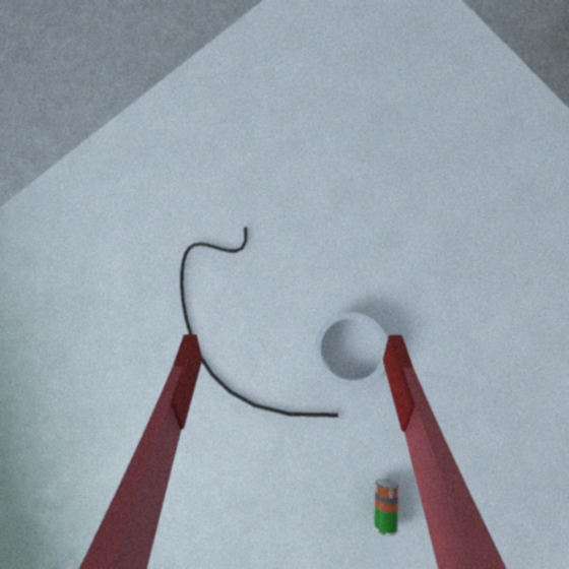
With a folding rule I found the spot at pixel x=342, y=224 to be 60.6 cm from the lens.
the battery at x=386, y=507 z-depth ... 49.3 cm
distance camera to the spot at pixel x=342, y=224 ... 60.6 cm
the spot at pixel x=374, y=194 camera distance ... 59.9 cm
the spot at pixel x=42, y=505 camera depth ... 68.7 cm
